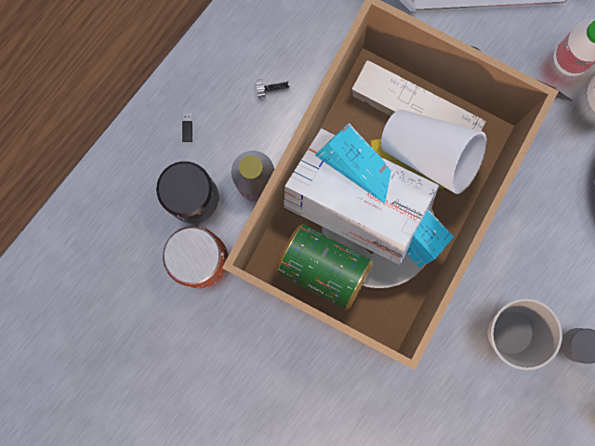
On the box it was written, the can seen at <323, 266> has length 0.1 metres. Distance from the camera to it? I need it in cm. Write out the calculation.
Physical size ~ 10.0 cm, as given
Edges: (285, 246), (361, 286)
Size in the image = sqrt((361 - 285)**2 + (286 - 246)**2) = 86 px
Focal length ~ 1060 px
Depth = focal length * physical size / size in the image = 1060 * 10.0 / 86 = 123.3 cm
